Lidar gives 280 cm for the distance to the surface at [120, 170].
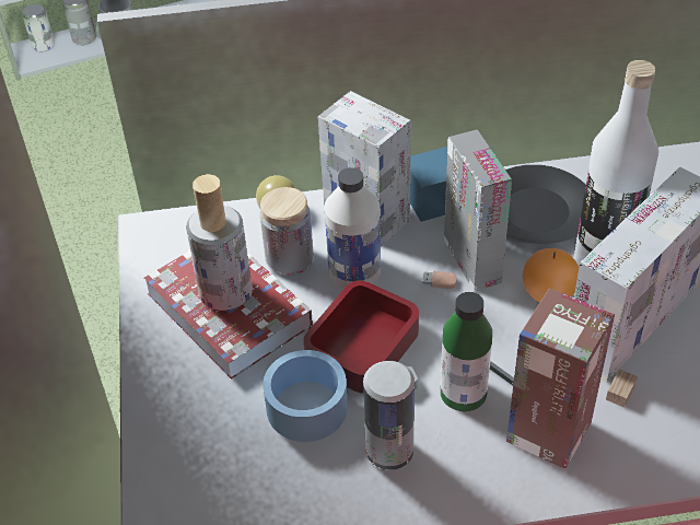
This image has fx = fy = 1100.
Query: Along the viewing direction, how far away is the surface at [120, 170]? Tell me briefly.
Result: The depth is 280 cm.
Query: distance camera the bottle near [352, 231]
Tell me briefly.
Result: 130.9 cm.
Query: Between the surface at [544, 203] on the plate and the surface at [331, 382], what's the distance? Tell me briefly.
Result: Straight line: 41 cm.
